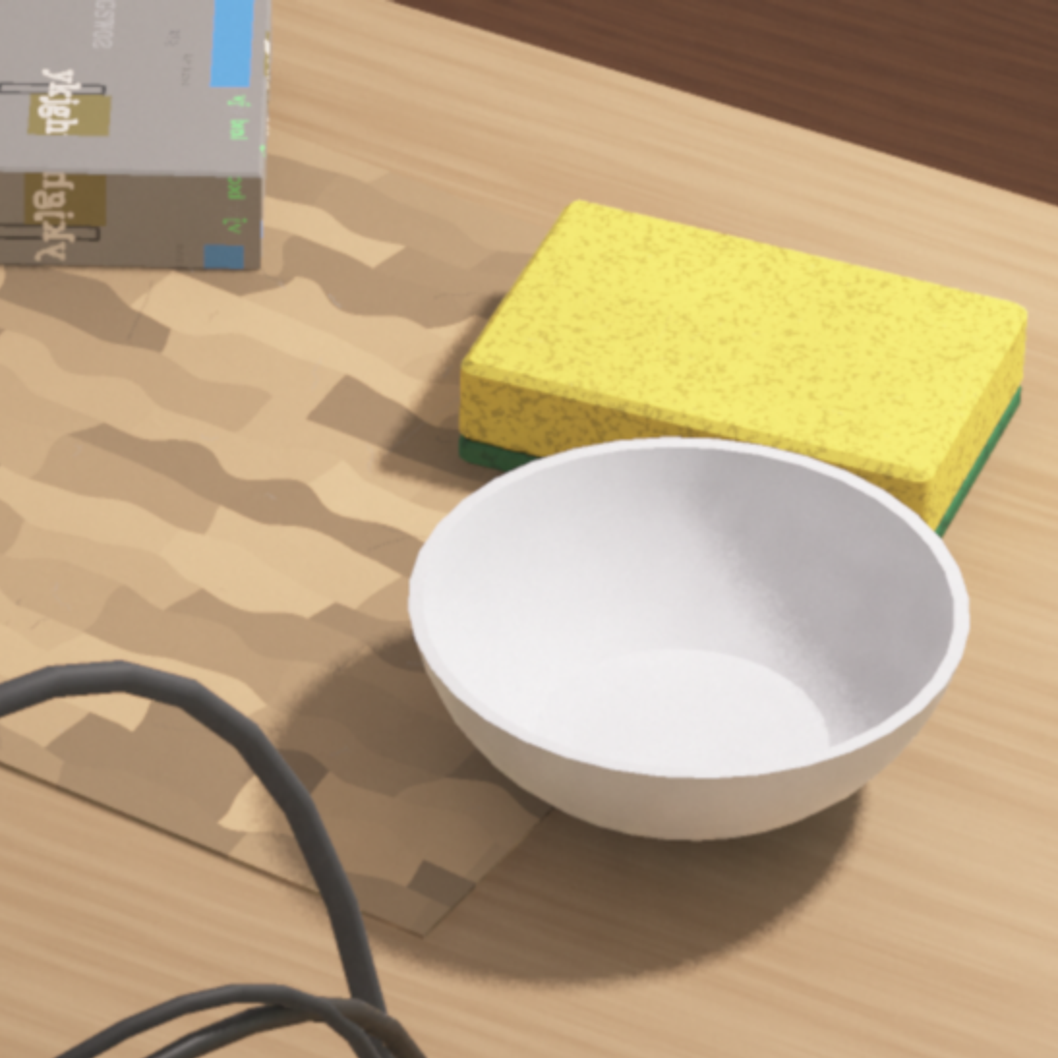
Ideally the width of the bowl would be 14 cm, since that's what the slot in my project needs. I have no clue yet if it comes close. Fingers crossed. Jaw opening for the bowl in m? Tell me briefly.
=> Just about 0.12 m.
